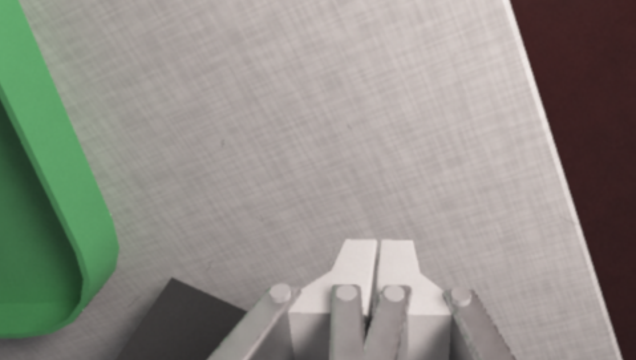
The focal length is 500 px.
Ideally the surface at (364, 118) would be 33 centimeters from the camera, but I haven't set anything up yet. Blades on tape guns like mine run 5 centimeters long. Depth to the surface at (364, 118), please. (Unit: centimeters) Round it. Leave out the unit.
18

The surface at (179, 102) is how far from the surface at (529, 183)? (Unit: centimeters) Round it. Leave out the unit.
14

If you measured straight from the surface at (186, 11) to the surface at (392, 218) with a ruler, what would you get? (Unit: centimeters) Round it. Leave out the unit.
11

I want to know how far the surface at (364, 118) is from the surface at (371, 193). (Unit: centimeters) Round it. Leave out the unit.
3

